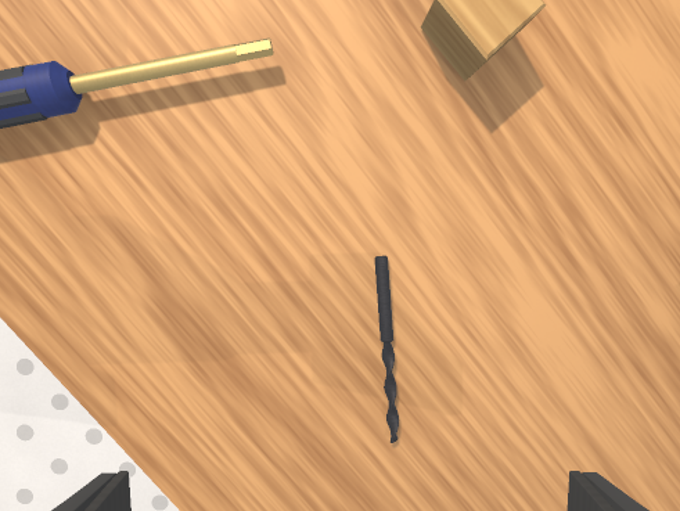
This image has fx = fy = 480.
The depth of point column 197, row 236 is 14.8 cm.
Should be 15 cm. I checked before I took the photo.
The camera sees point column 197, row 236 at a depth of 15 cm.
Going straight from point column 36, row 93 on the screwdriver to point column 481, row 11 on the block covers 12.1 cm.
